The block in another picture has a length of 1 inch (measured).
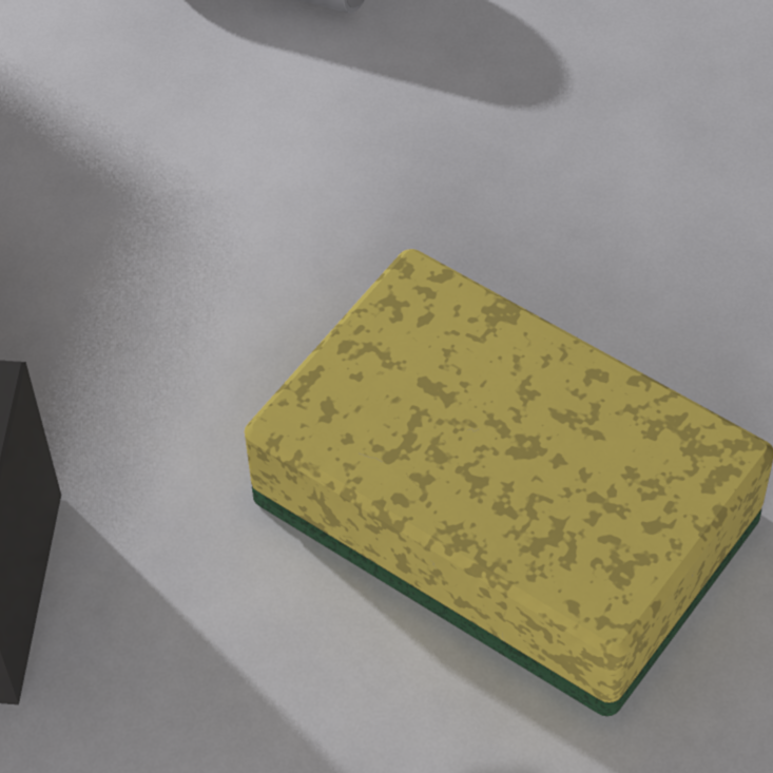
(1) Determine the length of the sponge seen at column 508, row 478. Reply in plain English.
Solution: The true length of the sponge seen at column 508, row 478, not its pixel size, is 4 inches.
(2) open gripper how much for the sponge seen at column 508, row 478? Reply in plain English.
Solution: Width-wise, the sponge seen at column 508, row 478 comes in at 3 inches.
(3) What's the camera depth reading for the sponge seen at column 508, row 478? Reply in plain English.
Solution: The scene depth at the sponge seen at column 508, row 478 is 20 inches.
